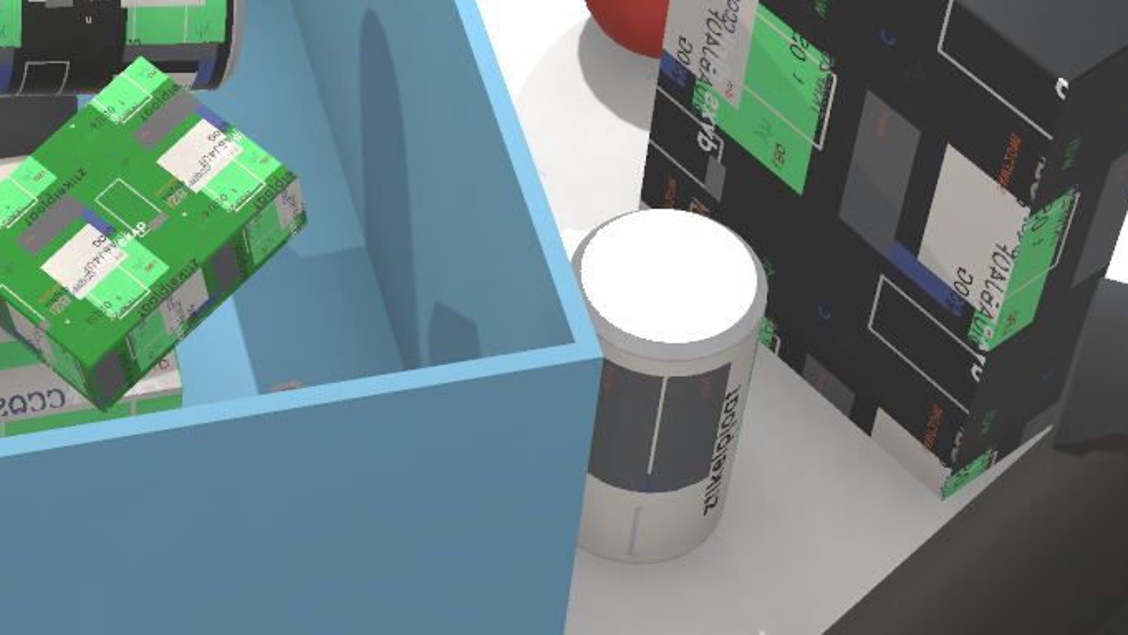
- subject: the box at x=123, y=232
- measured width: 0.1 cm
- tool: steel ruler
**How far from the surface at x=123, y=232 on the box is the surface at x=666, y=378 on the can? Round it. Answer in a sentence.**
That's roughly 0.19 metres.

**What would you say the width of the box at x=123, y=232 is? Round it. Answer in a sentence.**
About 0.1 metres, going by the photo. Is 0.1 cm a typo?

